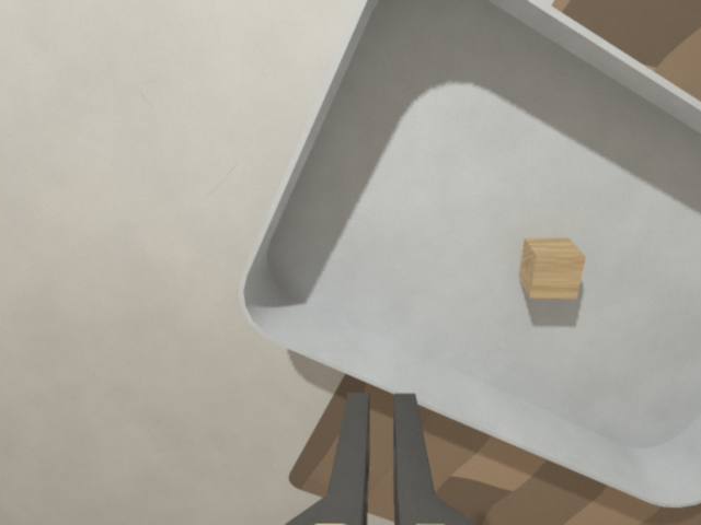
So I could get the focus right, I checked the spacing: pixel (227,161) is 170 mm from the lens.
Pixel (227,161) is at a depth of 170 mm.
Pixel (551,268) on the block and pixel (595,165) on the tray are 40 mm apart.
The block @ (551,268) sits 154 mm from the camera.
